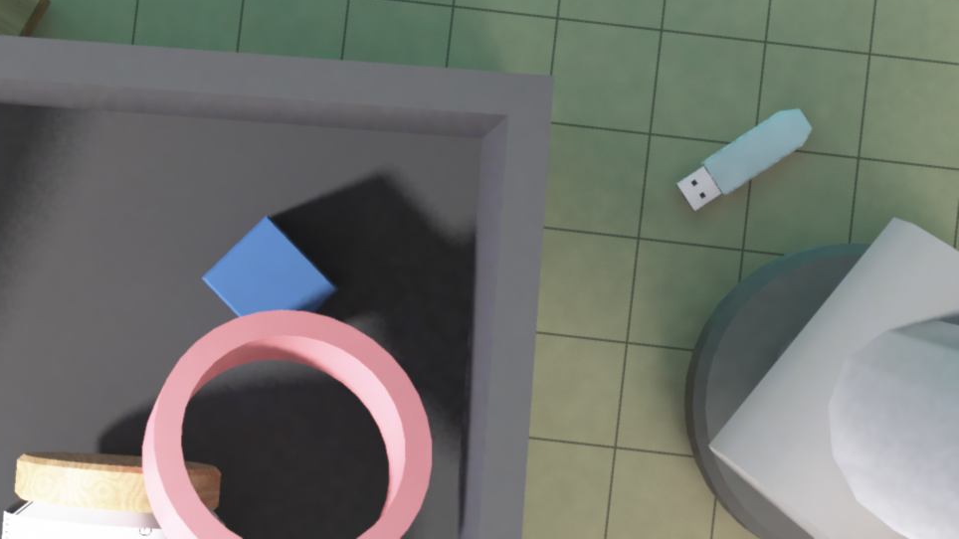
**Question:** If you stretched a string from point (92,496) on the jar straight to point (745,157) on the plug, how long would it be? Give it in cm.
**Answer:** ~26 centimeters.

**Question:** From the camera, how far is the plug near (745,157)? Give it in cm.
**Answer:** ~119 centimeters.

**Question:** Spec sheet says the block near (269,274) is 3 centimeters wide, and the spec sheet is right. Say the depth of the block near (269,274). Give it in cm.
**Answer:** ~112 centimeters.

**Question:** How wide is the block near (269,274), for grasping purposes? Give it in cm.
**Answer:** 3 centimeters.

